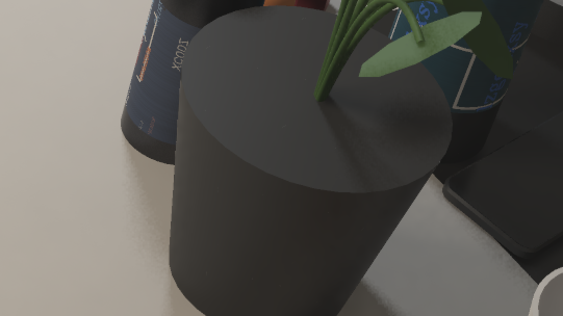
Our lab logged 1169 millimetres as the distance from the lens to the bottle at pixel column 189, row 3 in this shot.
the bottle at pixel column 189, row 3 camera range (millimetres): 1169
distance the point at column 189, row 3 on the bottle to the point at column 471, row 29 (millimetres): 211
